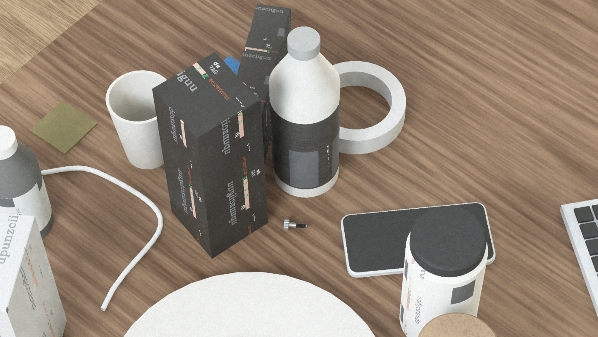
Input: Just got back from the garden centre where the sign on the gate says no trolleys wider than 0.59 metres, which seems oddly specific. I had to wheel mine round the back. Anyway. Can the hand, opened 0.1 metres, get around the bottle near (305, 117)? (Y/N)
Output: Y
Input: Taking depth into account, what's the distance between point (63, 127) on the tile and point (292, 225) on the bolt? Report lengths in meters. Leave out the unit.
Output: 0.27
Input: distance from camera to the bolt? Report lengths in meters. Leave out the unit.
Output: 1.41
